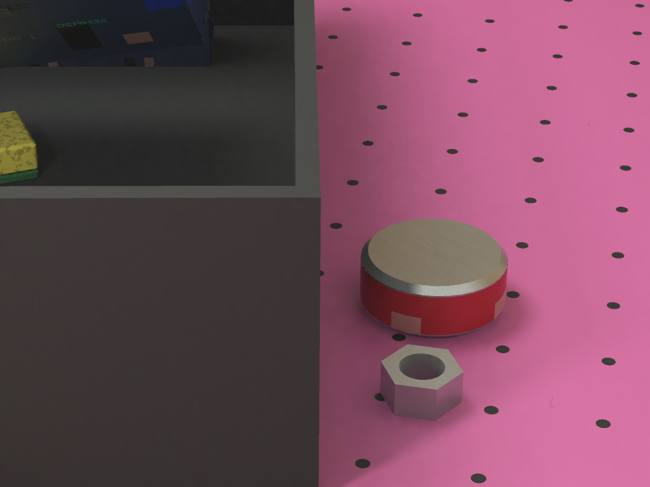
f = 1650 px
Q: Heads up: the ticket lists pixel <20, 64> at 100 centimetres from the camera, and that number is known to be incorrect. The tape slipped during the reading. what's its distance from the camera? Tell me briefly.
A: Around 110.1 centimetres.
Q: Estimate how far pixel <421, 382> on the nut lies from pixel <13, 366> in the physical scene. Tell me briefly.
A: Looks like 21.8 centimetres.
